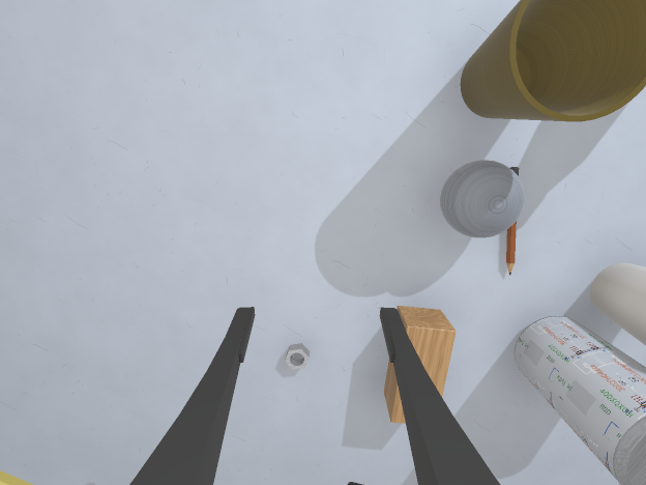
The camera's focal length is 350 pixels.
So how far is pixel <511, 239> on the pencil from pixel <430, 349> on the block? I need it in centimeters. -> That's roughly 11.2 cm.
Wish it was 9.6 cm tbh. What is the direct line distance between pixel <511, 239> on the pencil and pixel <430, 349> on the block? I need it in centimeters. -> 11.2 cm or so.
